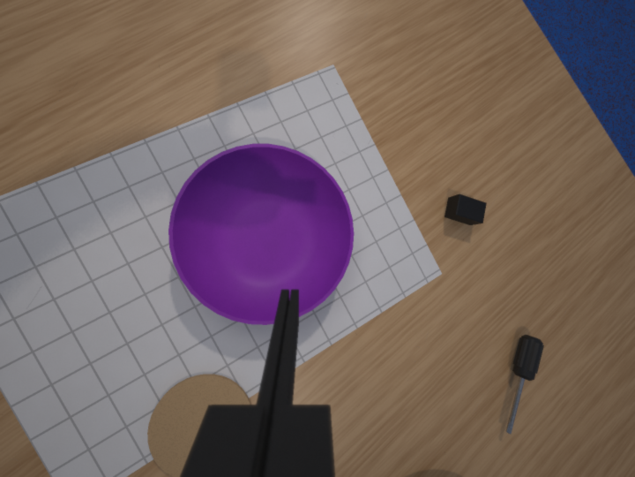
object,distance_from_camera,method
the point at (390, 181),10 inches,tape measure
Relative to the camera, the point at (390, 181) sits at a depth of 10 inches.
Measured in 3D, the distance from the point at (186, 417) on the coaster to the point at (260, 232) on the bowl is 6 inches.
